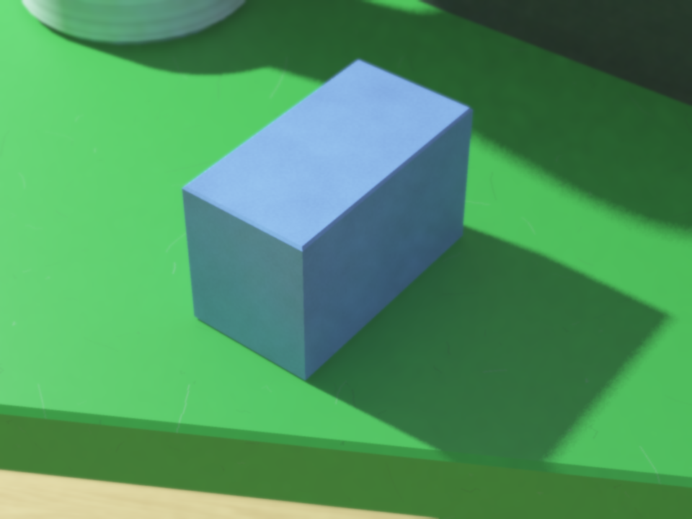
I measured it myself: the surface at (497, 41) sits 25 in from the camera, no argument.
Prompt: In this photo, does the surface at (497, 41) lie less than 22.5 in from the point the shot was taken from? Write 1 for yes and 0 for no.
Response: 0

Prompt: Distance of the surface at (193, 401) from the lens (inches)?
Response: 18.3 in

